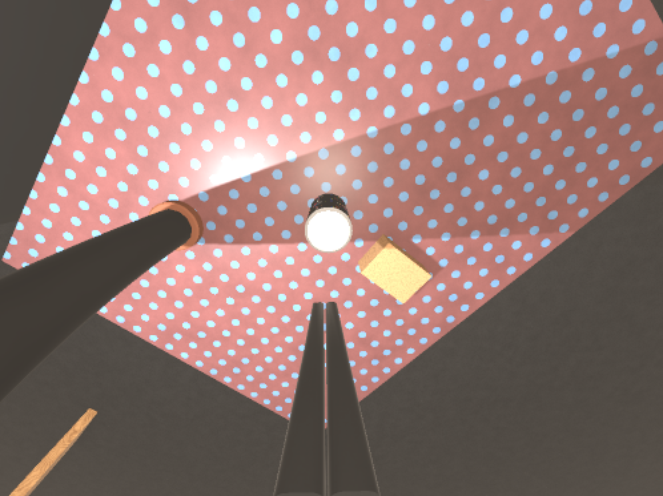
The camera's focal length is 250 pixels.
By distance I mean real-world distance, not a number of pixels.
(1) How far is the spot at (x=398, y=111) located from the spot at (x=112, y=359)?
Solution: Straight line: 188.3 cm.
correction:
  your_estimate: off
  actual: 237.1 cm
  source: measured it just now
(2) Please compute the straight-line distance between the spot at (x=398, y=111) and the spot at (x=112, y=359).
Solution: 237.1 cm
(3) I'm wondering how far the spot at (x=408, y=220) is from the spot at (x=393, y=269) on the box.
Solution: 12.1 cm
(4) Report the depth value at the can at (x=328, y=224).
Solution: 42.8 cm.
